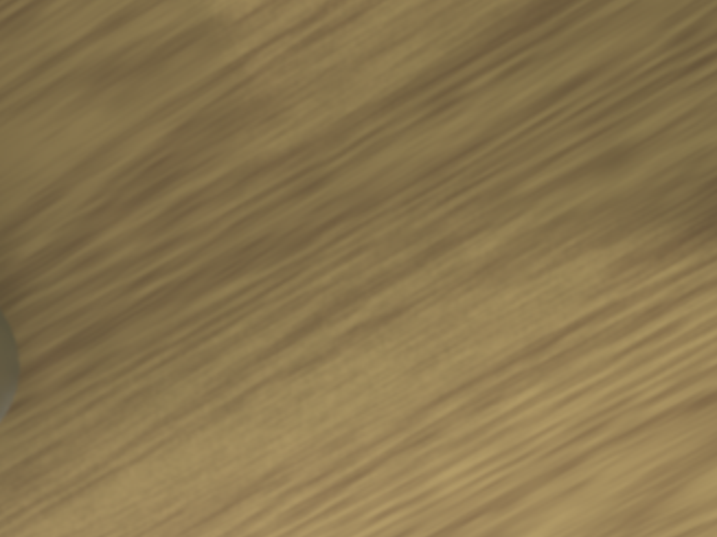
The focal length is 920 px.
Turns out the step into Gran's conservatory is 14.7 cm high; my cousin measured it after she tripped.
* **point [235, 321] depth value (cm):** 22.2
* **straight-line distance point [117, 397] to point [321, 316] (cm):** 5.4
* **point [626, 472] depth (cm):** 22.1
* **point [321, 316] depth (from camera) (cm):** 22
